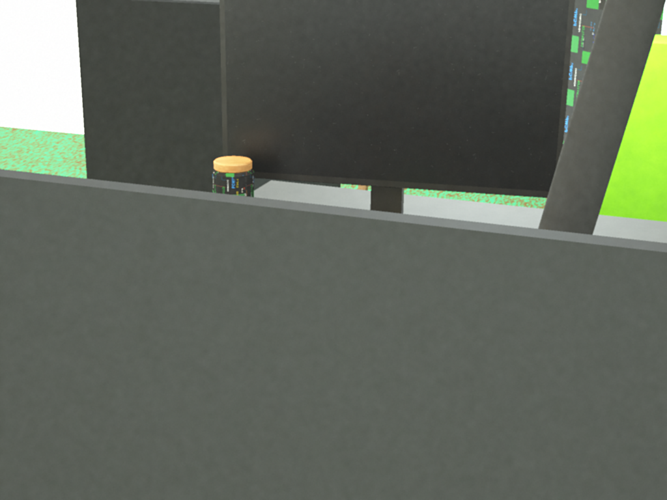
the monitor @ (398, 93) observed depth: 176 cm
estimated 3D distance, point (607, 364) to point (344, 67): 113.4 cm
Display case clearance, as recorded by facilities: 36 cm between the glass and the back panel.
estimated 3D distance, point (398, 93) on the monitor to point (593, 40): 475.4 cm
